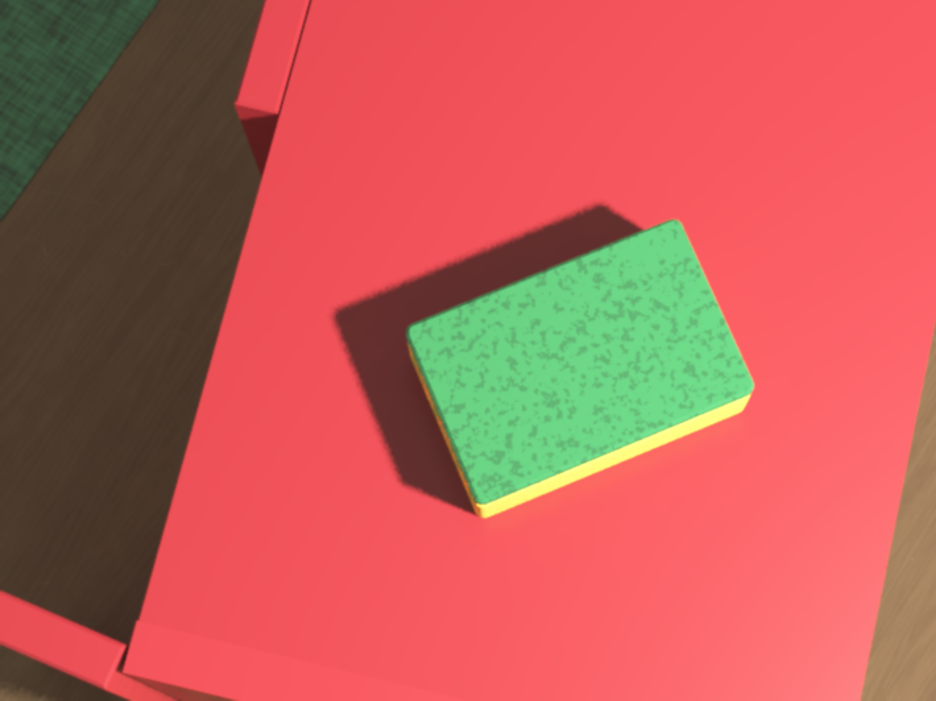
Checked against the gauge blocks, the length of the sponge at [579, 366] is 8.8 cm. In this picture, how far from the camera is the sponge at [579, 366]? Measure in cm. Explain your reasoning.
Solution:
True span ≈ 8.8 cm (as stated)
Endpoints: (440, 424), (718, 308)
Span in the image = √((718 − 440)² + (424 − 308)²) = 301 px
Focal length ≈ 2240 px
Depth = focal length × true span ÷ span in the image = 2240 × 8.8 ÷ 301 = 65.5 cm
